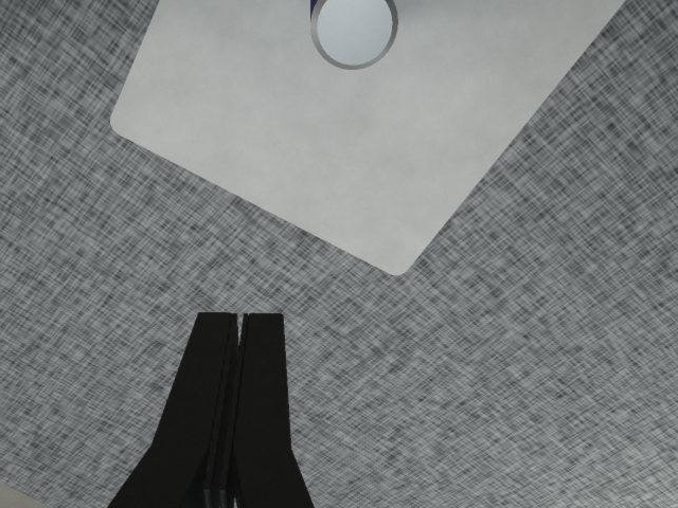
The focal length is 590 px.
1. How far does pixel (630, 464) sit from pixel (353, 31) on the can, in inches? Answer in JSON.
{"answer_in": 26.8}
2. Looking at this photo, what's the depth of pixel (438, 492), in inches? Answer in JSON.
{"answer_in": 31.3}
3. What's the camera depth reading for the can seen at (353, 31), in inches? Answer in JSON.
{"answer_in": 14.1}
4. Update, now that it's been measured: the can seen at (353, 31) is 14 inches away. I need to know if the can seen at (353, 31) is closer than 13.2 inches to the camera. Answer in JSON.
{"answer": false}
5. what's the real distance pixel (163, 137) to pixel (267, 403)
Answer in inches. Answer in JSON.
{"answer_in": 18.7}
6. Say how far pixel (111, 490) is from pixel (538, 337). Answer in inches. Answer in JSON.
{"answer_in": 22.7}
